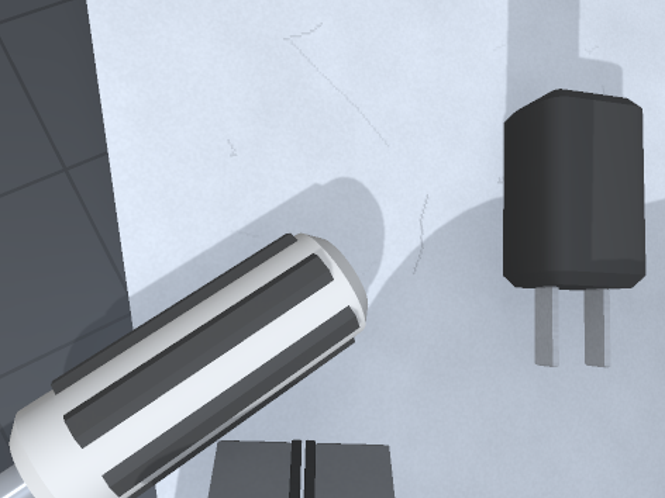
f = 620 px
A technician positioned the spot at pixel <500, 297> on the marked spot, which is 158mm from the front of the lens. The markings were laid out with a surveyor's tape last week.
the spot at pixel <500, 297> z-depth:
158mm
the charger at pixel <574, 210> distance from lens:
138mm
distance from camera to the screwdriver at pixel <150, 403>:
108mm
